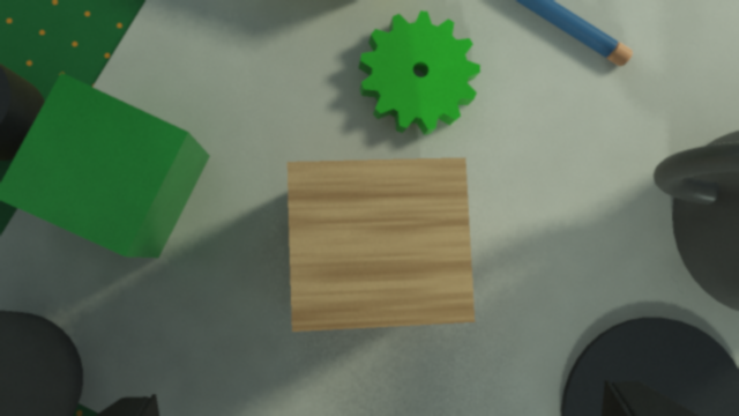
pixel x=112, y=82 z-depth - 0.263m
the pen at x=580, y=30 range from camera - 0.278m
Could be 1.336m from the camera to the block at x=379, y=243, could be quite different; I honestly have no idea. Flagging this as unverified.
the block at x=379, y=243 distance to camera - 0.196m
